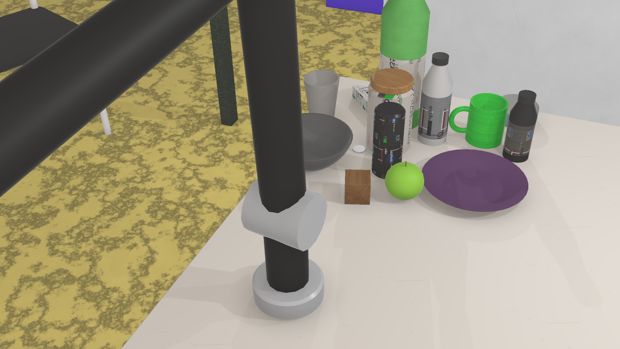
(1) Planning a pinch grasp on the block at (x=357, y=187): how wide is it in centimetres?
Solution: 4.2 cm
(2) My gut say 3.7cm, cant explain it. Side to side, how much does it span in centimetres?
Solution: 4.2 cm
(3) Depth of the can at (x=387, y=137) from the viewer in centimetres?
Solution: 112.7 cm
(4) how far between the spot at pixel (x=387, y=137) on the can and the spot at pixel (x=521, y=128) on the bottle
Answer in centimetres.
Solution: 24.9 cm
